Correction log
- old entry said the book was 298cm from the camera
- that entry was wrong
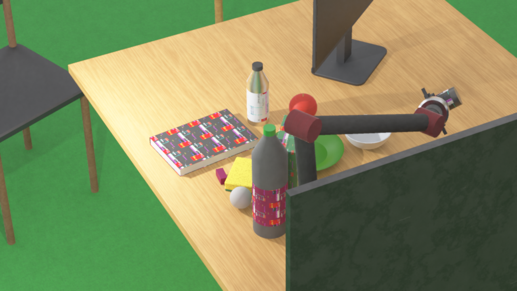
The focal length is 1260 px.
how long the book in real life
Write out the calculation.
Distance ≈ 342.0 cm
Endpoints: (162, 157), (245, 126)
Apparent size = √((245 - 162)² + (157 - 126)²) = 89 px
Actual size = distance × apparent size / focal length = 342.0 × 89 / 1260 = 24.2 cm
